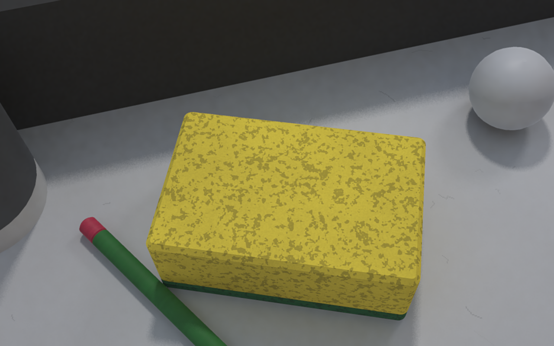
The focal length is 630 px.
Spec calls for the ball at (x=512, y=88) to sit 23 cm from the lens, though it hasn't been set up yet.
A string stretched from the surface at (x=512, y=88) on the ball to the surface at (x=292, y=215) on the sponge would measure 12 cm.
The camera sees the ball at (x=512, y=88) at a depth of 28 cm.
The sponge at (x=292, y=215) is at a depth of 25 cm.
